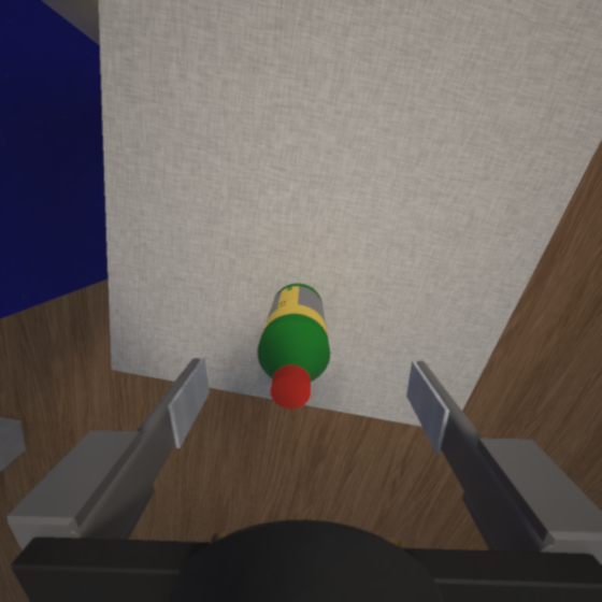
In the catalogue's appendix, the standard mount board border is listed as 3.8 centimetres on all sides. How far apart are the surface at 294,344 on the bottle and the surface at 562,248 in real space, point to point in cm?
124.9 cm
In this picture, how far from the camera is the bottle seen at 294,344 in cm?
22.2 cm
